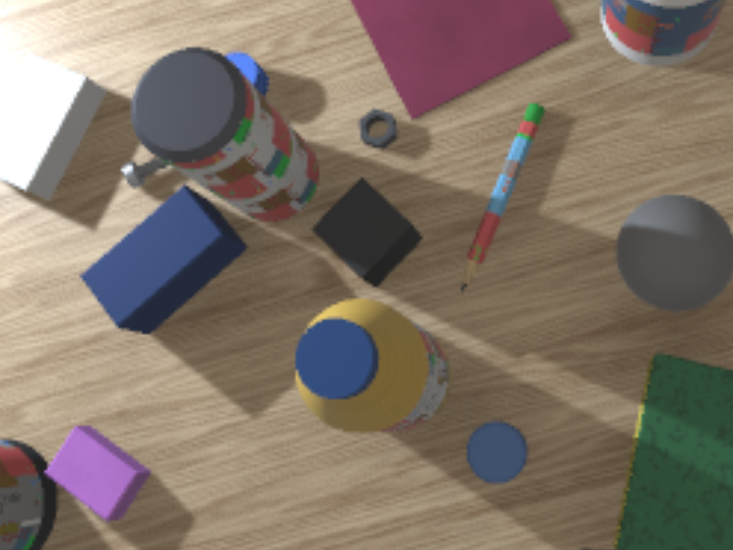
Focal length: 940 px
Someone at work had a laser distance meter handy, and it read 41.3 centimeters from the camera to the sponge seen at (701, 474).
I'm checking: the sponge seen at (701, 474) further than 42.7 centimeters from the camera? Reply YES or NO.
NO
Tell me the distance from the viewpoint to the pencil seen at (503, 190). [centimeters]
46.8
